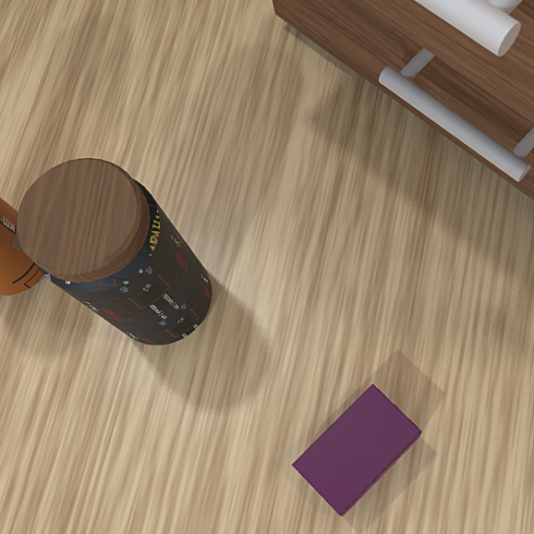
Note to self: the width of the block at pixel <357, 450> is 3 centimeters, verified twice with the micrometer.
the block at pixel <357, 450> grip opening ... 3 centimeters
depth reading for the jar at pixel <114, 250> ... 23 centimeters
